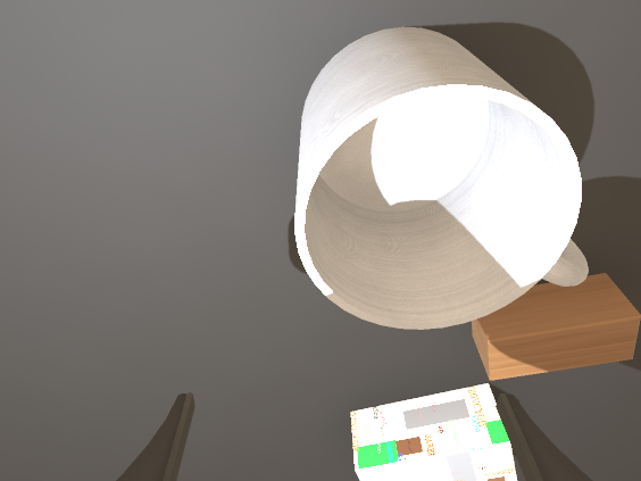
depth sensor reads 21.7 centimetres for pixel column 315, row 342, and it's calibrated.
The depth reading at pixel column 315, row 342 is 21.7 centimetres.
